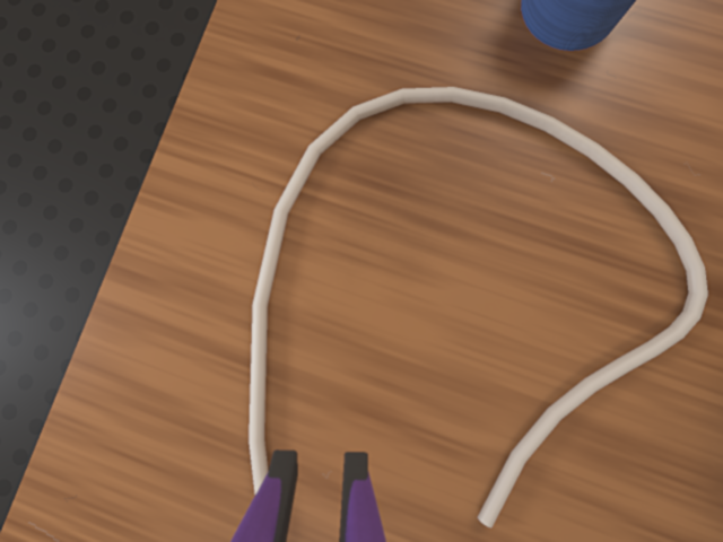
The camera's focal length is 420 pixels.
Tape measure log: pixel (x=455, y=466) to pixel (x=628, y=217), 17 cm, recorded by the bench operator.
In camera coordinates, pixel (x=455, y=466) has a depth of 23 cm.
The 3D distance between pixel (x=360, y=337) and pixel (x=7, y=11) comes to 31 cm.
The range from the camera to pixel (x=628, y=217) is 24 cm.
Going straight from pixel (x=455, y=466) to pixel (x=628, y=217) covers 17 cm.
